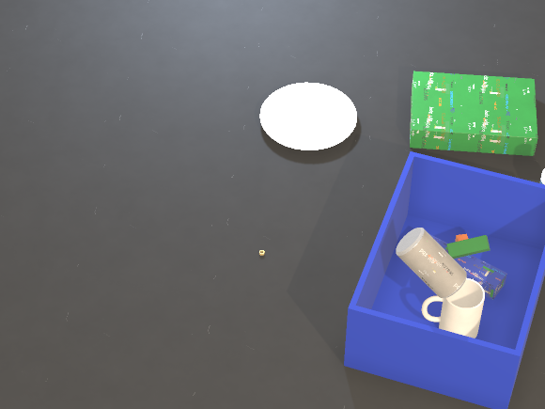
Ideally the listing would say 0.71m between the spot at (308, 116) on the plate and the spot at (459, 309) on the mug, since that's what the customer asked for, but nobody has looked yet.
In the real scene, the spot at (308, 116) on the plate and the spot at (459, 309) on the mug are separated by 0.66m, point to point.
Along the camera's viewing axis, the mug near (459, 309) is 2.36m out.
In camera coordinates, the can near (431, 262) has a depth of 2.31m.
